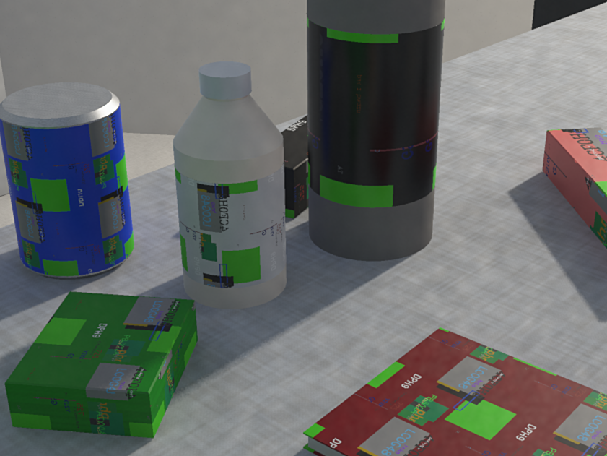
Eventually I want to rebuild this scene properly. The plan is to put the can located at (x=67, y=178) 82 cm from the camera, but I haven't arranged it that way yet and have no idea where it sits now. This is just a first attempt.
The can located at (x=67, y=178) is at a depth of 62 cm.
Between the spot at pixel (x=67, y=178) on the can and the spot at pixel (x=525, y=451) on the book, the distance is 32 cm.
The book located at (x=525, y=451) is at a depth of 48 cm.
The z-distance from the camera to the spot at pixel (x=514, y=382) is 53 cm.
